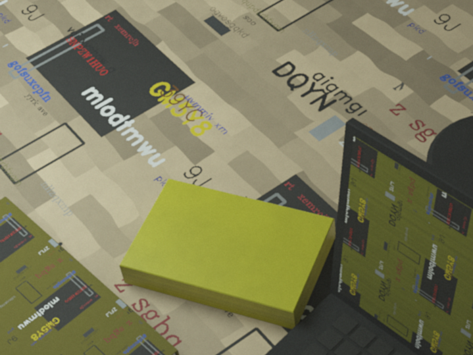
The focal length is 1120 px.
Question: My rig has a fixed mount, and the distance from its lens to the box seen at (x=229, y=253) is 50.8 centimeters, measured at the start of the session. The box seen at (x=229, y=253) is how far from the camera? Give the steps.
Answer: Distance = 50.8 cm (your figure)
There's nothing to calculate: the depth is 50.8 cm.
